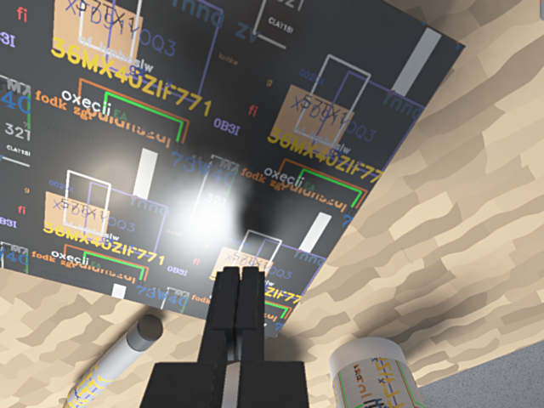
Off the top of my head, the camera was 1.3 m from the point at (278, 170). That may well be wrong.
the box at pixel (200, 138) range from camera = 0.11 m.
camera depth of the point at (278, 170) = 0.117 m.
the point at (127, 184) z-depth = 0.12 m.
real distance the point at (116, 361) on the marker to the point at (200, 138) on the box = 0.162 m.
